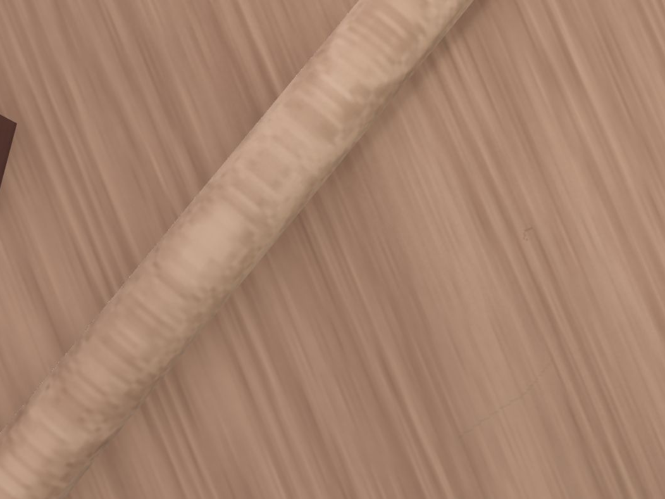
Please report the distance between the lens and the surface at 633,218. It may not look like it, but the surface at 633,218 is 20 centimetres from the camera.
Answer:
20 centimetres
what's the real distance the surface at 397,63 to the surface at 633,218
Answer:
about 6.7 centimetres
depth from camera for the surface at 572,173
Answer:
about 20 centimetres
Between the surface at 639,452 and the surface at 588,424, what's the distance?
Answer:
about 1.3 centimetres
